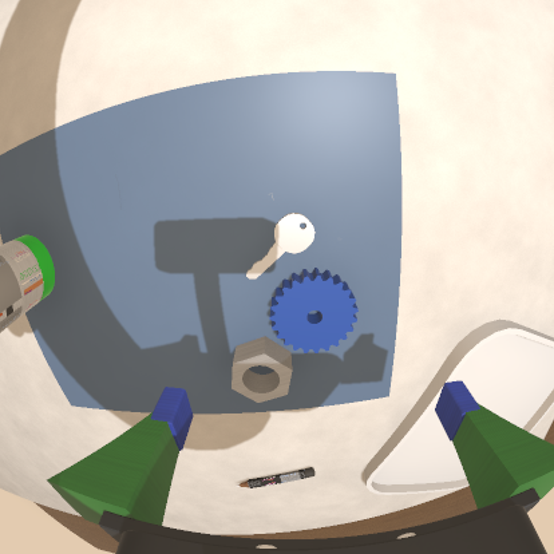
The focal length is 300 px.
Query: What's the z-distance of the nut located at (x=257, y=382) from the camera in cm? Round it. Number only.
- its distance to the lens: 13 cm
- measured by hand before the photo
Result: 13
